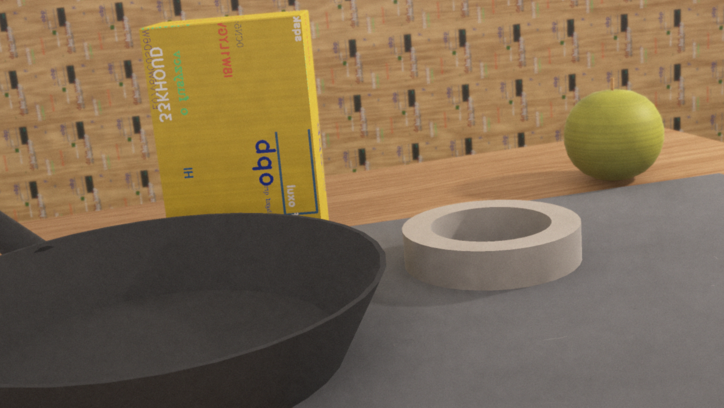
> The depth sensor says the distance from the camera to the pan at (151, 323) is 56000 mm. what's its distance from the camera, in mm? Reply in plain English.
About 517 mm, going by the photo. Is 56000 mm a typo?
